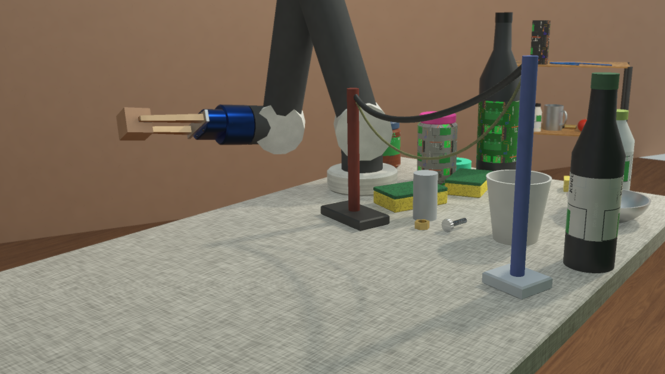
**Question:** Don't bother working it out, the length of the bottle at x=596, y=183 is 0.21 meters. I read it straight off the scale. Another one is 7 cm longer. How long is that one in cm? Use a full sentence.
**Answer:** It works out to 28 cm.

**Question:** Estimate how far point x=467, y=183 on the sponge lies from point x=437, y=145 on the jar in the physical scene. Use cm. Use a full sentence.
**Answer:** Point x=437, y=145 on the jar and point x=467, y=183 on the sponge are 8.9 cm apart.

